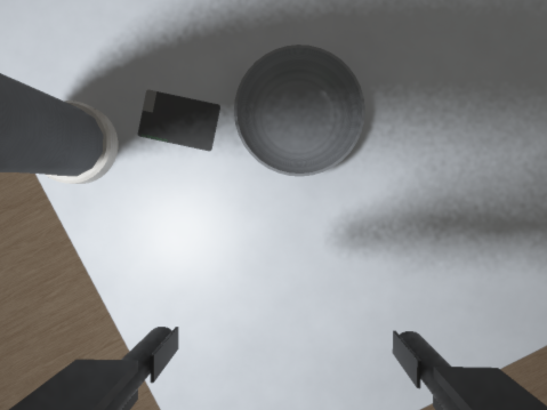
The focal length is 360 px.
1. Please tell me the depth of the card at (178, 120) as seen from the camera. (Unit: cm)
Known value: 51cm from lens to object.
51 centimetres
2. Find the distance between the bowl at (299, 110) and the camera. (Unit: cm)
50.2 centimetres
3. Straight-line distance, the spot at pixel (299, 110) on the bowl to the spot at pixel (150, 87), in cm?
21.5 centimetres
